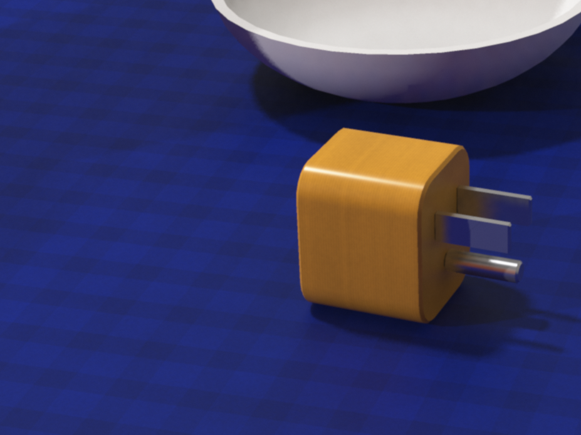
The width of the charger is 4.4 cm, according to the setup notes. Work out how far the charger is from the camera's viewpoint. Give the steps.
Physical size = 4.4 cm (your figure)
Opposite edges: (297, 212), (511, 244)
Apparent size = sqrt((511 - 297)**2 + (244 - 212)**2) = 216 px
Focal length ~ 2090 px
Distance from the camera = focal length * physical size / apparent size = 2090 * 4.4 / 216 = 42.6 cm
